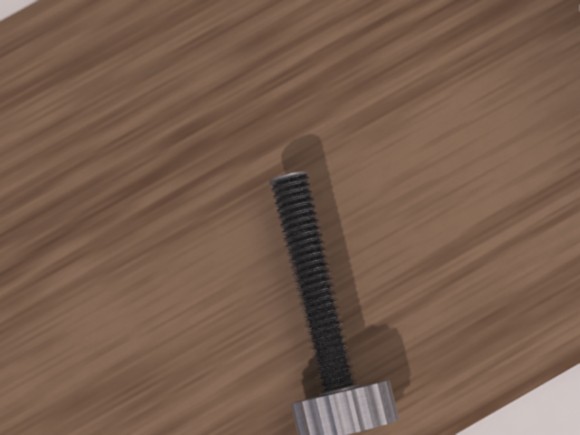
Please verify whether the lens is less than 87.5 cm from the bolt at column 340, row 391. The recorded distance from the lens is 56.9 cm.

yes

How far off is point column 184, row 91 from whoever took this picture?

about 60.7 cm

